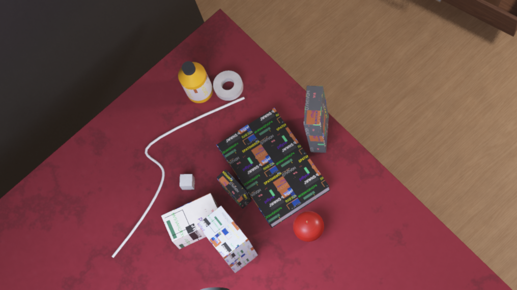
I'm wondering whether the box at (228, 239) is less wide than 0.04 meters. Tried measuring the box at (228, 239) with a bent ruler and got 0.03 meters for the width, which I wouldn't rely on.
no
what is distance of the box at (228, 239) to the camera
2.03 meters
